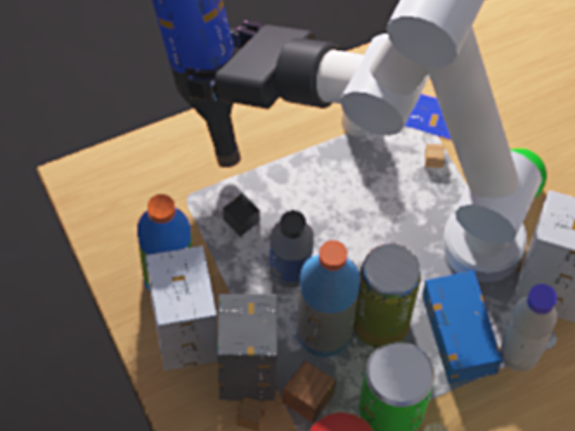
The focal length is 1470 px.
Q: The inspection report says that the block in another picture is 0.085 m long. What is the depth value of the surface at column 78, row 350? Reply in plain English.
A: Roughly 2.35 m.
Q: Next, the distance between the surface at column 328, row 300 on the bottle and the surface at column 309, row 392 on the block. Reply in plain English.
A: Approximately 0.12 m.
